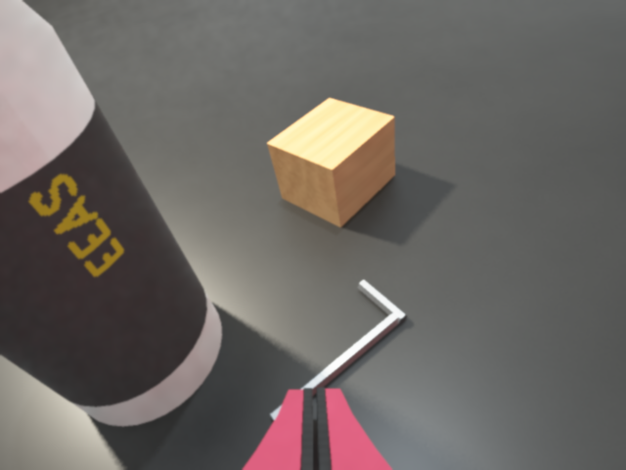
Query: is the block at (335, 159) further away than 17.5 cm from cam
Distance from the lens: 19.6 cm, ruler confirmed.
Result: yep
